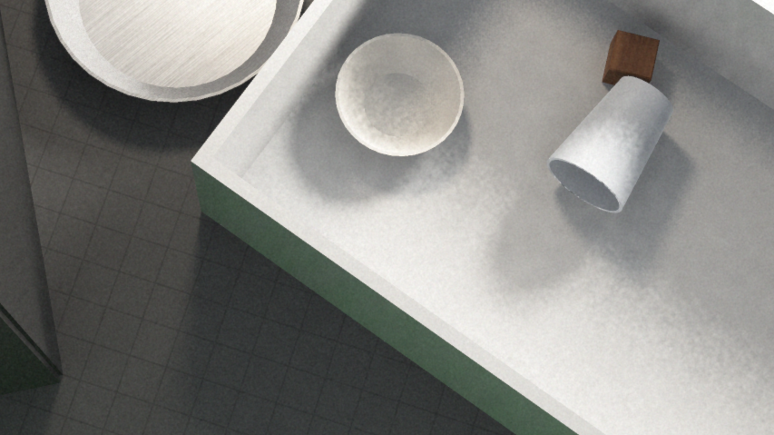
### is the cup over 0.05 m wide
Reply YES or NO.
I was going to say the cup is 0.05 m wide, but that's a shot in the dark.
YES.

